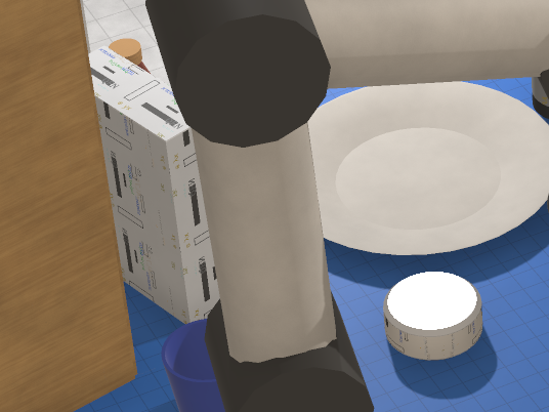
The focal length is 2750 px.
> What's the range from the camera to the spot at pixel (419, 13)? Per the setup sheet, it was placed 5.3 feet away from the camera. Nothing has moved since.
Depth: 5.3 feet.
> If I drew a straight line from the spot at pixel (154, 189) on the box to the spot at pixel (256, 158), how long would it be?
1.2 feet
